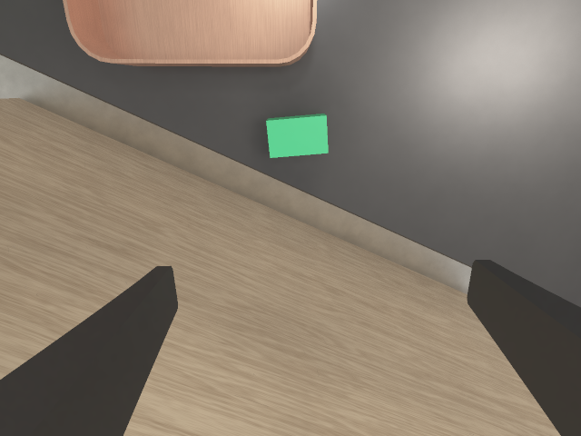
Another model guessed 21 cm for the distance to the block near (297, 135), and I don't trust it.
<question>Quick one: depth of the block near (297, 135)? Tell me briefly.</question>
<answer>36.8 cm from the camera.</answer>
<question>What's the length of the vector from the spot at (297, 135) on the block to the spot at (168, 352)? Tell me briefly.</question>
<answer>Estimated: 37.8 cm.</answer>
